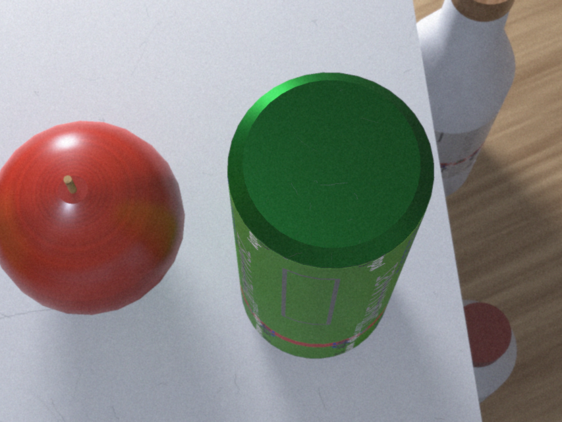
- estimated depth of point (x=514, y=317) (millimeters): 704
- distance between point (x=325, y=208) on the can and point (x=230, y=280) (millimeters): 138
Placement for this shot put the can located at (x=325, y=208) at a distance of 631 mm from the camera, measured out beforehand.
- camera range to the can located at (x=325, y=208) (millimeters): 631
